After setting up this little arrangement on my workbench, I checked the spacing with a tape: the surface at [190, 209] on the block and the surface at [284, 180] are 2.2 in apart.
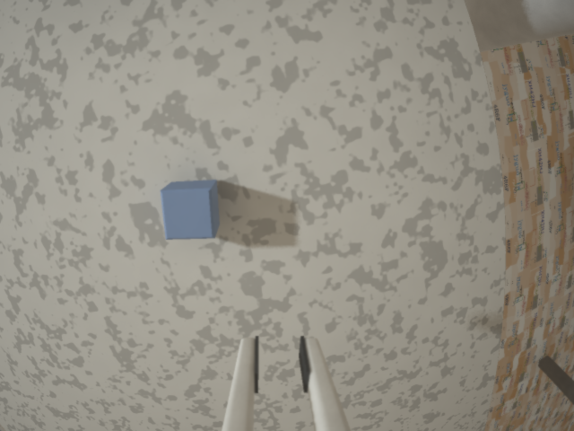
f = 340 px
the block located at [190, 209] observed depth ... 6.4 in
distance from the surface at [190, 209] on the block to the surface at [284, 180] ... 2.2 in
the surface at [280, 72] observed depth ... 6.8 in
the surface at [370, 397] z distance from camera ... 9.6 in
